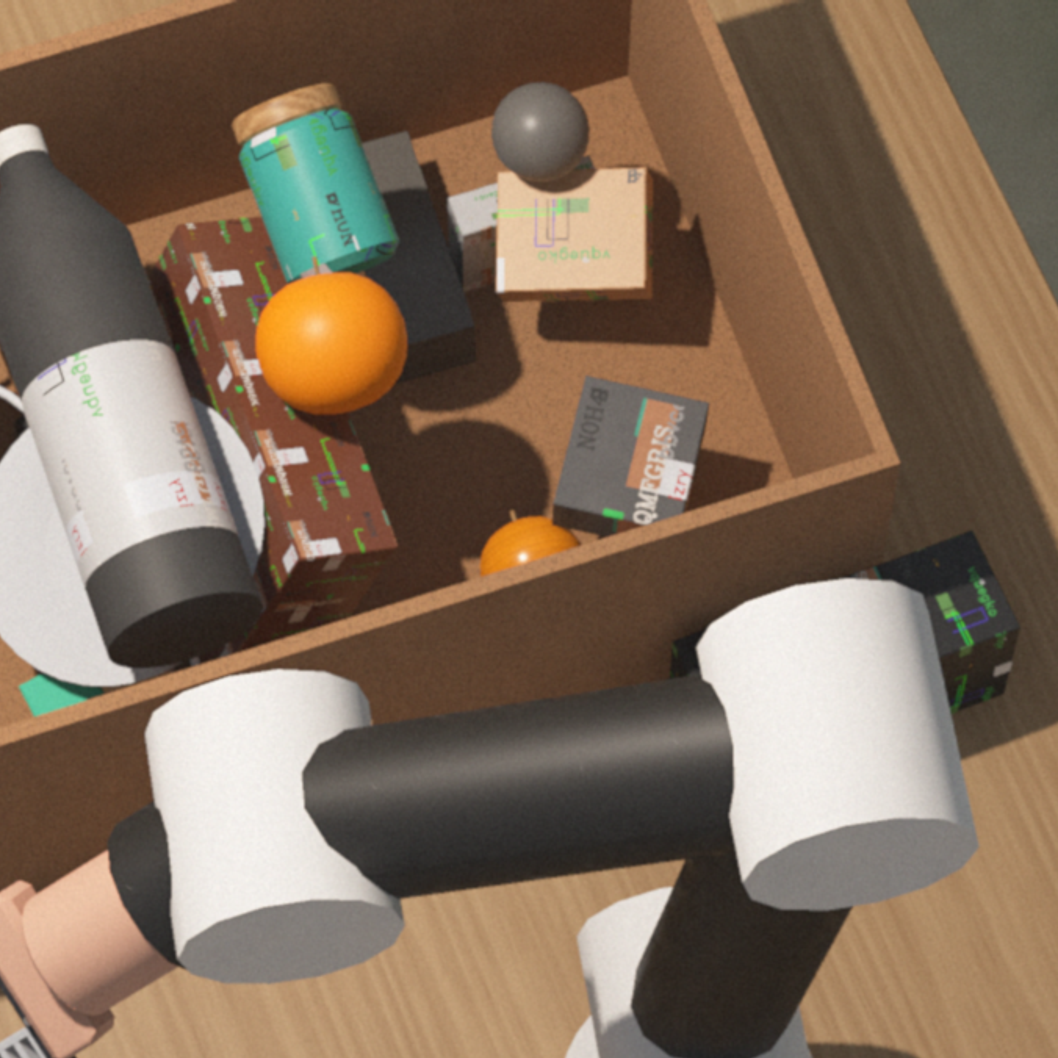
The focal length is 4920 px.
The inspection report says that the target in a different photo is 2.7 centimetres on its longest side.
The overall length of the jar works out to 10 centimetres.
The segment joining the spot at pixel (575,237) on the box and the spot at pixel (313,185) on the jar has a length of 19 centimetres.
